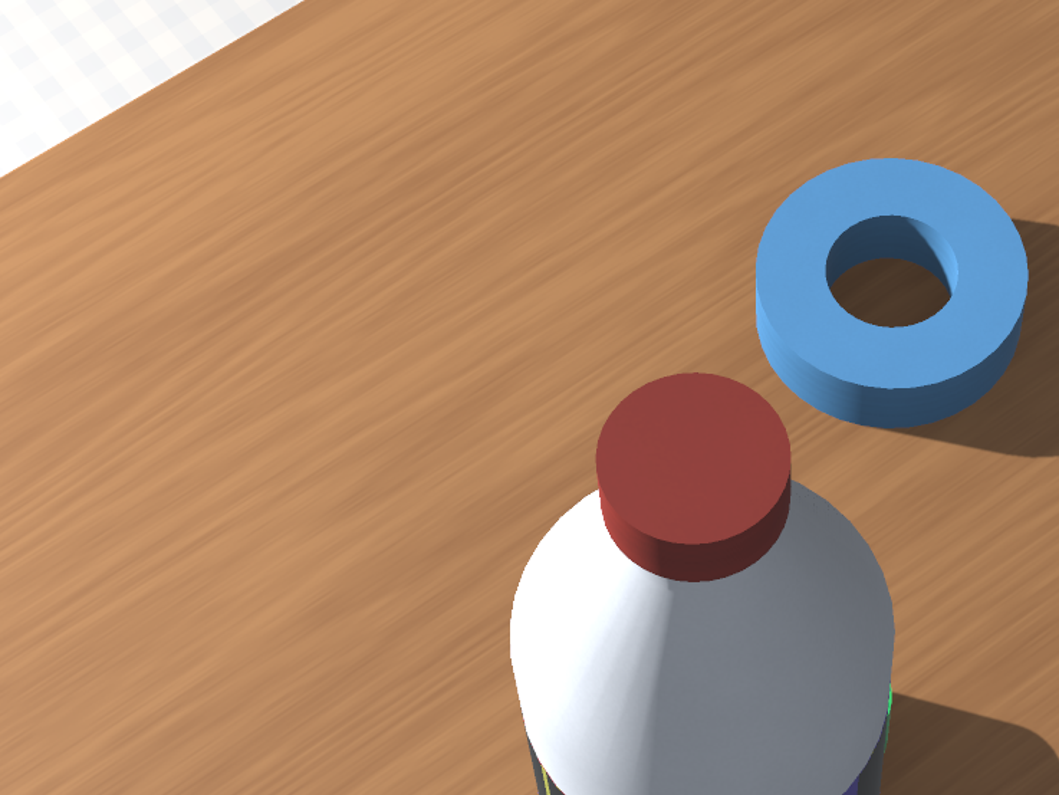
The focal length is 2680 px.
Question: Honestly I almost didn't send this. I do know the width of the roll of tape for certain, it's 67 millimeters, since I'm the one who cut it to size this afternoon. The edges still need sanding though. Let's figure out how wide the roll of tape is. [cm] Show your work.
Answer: True span ≈ 6.7 cm (from the question)
So the width is 6.7 cm.
